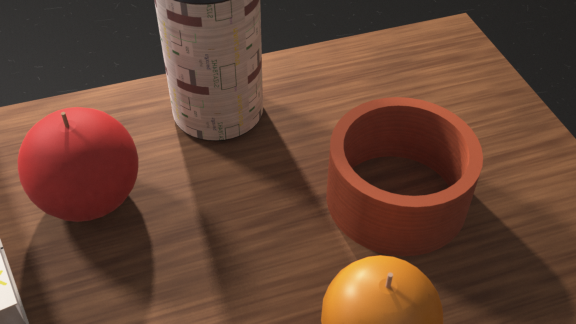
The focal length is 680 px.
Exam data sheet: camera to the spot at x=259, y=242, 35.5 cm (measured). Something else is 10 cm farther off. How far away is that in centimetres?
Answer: 45.5
